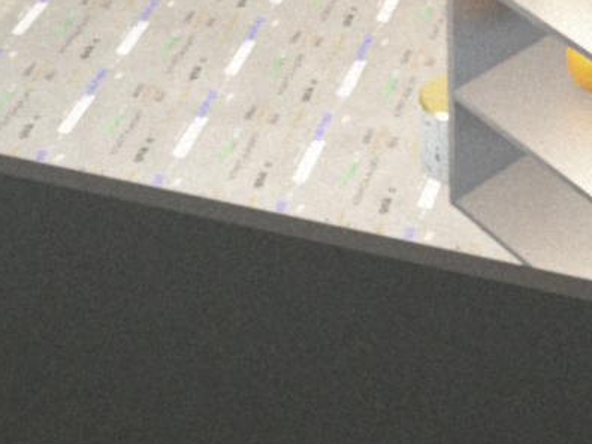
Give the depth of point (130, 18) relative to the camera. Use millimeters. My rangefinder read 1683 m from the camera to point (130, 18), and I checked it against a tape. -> About 1683 millimeters, going by the photo. Is 1683 m a typo?
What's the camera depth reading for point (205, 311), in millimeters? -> around 1115 millimeters
